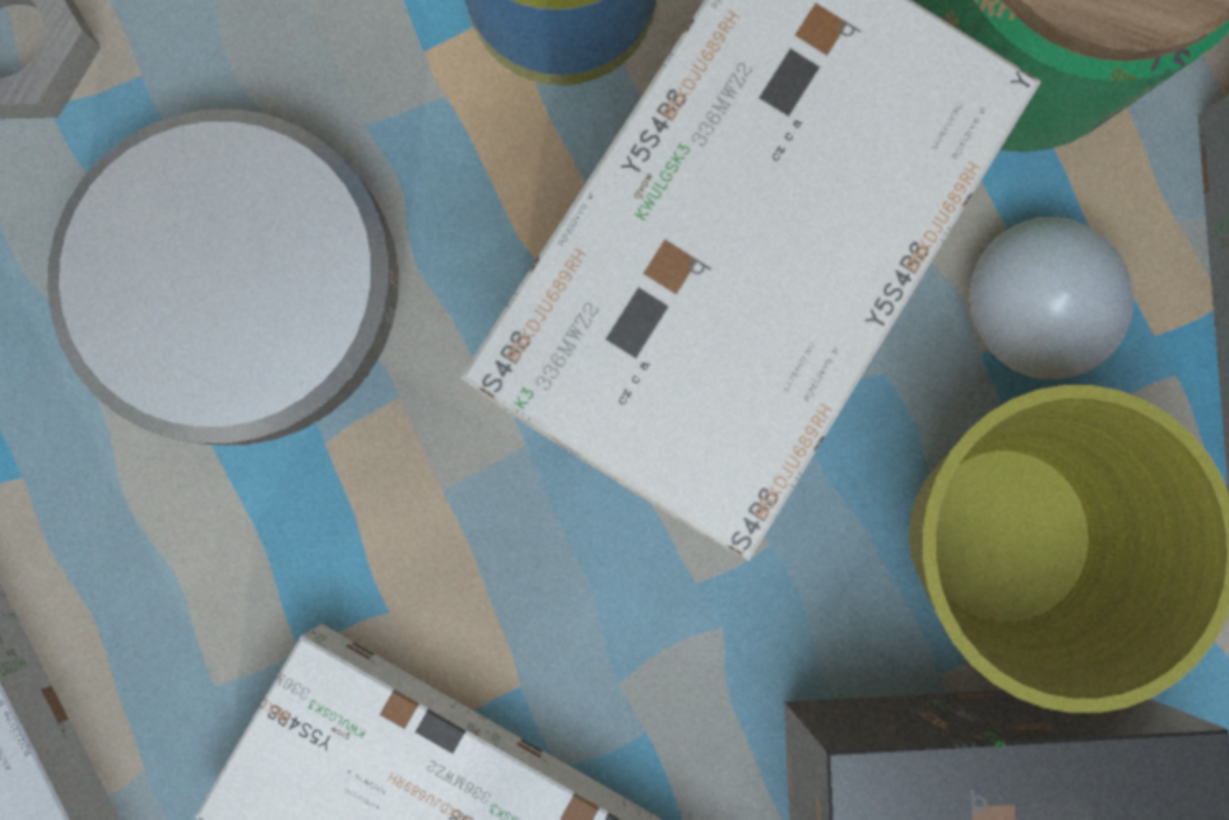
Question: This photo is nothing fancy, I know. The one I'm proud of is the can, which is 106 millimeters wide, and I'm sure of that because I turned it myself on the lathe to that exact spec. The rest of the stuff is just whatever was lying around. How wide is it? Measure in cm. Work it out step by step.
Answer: Physical size ~ 10.6 cm (as stated)
Answer: 10.6 cm
